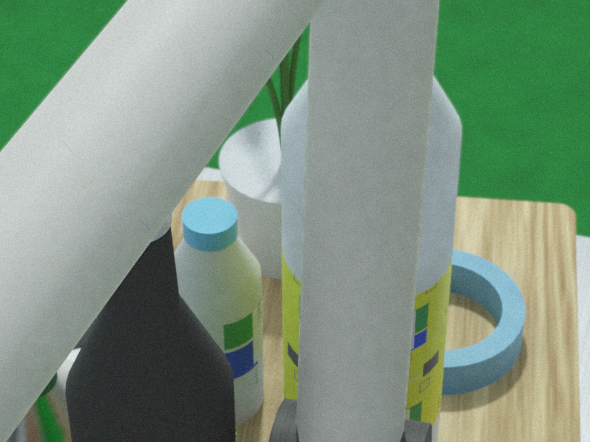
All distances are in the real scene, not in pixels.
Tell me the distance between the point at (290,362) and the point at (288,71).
Around 192 millimetres.
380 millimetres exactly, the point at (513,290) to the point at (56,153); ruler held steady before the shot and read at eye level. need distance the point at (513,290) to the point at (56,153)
380 millimetres.
